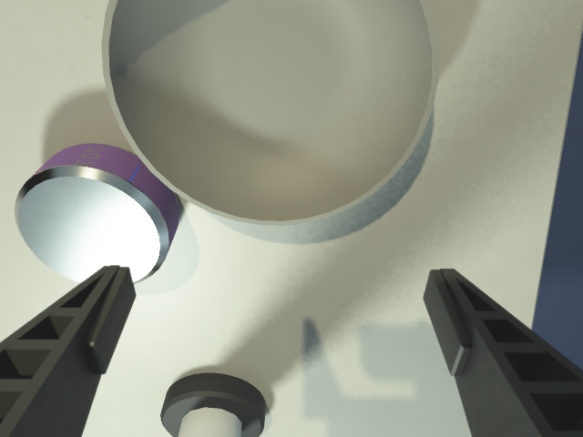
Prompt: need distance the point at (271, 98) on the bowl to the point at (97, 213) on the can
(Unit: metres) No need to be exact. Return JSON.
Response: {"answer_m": 0.11}

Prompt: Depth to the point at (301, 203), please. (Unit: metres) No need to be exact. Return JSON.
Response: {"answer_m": 0.24}

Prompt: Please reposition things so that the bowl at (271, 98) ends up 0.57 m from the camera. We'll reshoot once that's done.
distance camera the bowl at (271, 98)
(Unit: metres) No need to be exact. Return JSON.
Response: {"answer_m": 0.23}

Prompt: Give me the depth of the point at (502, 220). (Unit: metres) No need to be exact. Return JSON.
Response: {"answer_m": 0.28}

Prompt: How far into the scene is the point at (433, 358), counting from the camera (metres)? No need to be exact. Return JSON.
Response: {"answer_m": 0.36}

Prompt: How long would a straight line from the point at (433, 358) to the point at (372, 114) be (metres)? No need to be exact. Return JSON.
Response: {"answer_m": 0.22}

